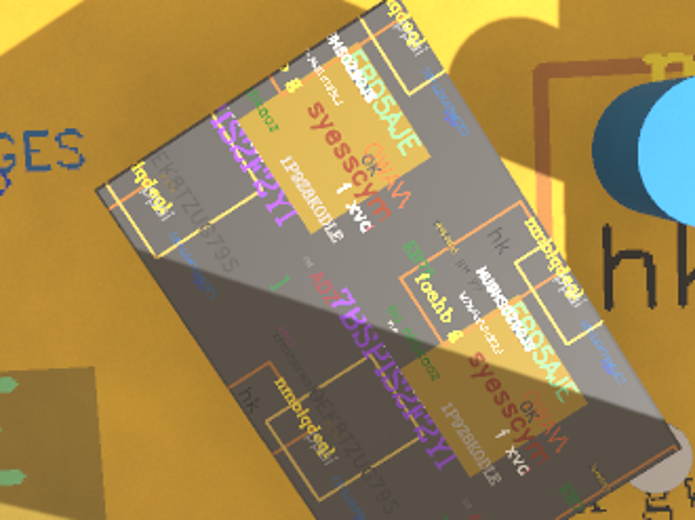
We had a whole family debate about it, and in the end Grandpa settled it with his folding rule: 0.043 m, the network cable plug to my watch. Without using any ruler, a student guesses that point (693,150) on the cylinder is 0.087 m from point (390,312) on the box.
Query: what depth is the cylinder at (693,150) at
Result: Approx. 0.2 m
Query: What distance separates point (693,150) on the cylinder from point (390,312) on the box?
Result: Approx. 0.073 m
